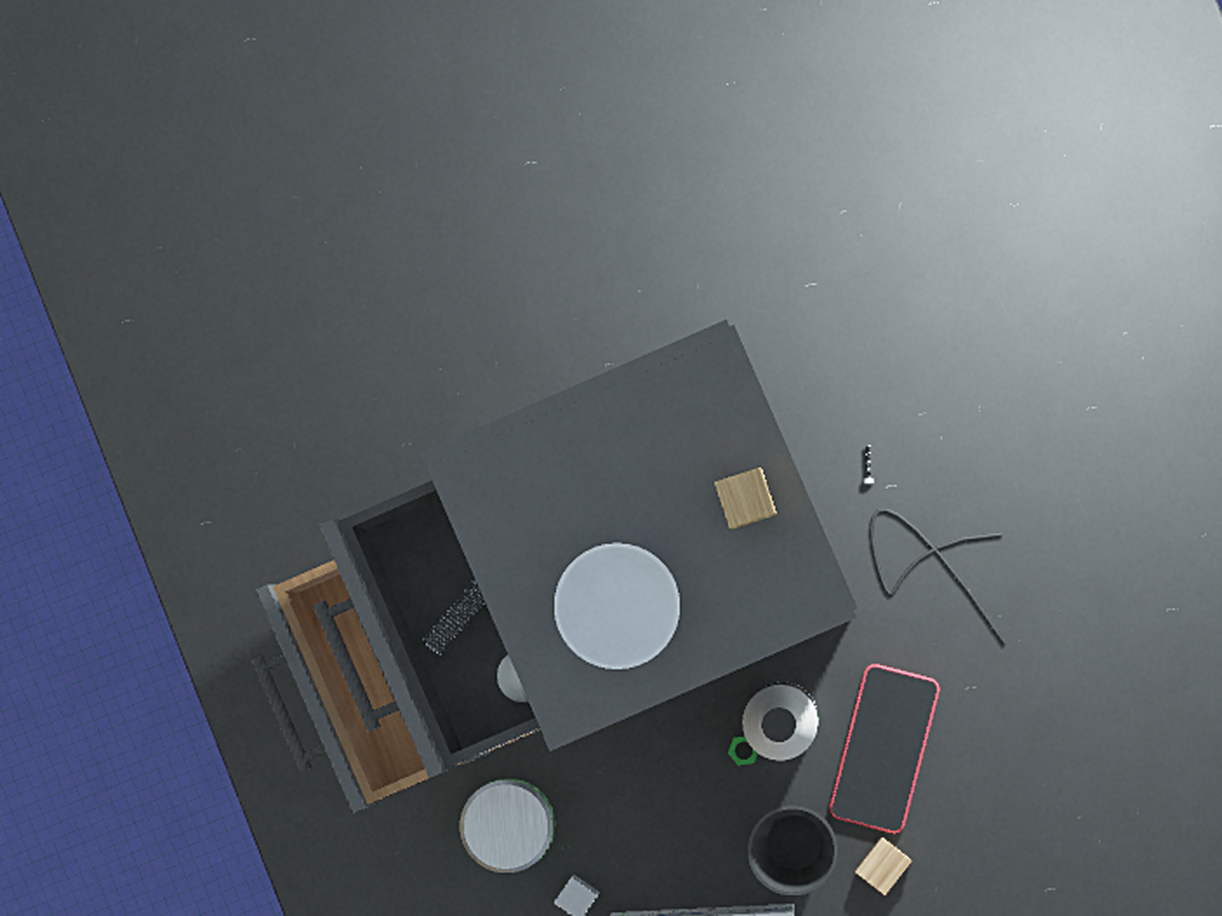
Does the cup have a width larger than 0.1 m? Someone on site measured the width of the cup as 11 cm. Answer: yep
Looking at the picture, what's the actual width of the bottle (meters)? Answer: 0.09 m
